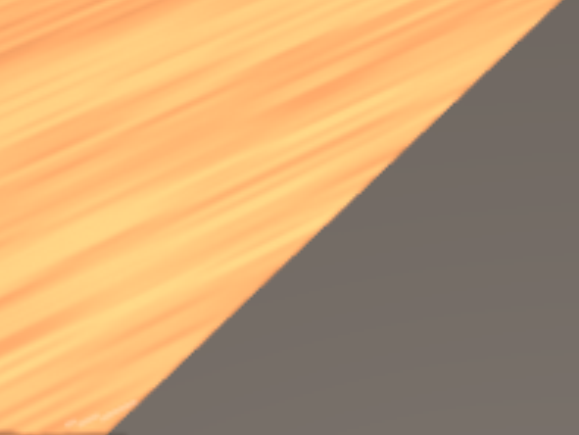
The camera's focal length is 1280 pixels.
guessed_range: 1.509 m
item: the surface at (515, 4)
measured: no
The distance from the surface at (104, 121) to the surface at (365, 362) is 0.057 m.
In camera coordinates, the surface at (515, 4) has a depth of 0.213 m.
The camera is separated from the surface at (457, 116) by 0.201 m.
